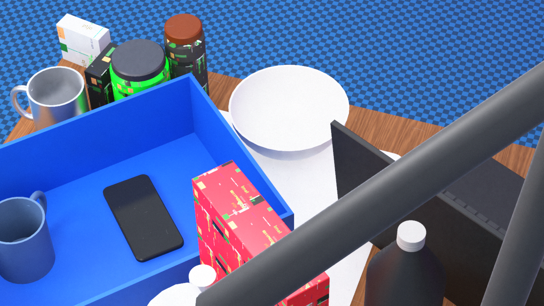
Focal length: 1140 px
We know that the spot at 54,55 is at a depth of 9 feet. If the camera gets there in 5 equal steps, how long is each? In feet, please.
1.8
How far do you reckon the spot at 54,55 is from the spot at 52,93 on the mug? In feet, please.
3.5
